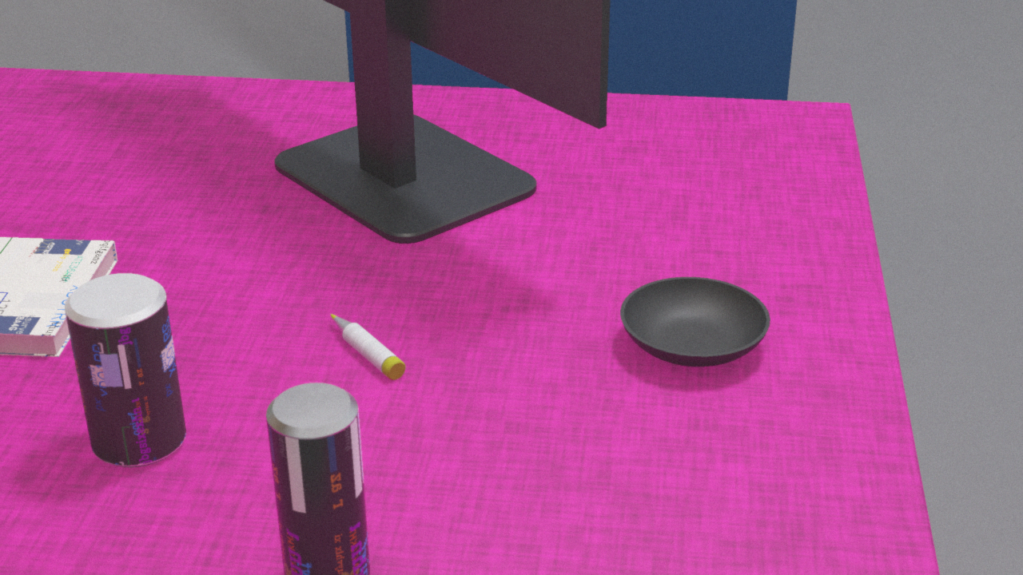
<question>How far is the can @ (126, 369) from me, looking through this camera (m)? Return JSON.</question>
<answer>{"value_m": 0.972}</answer>
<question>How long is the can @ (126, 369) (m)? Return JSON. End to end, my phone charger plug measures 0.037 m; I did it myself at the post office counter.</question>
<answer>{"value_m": 0.134}</answer>
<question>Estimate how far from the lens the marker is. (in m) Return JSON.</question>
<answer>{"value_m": 1.116}</answer>
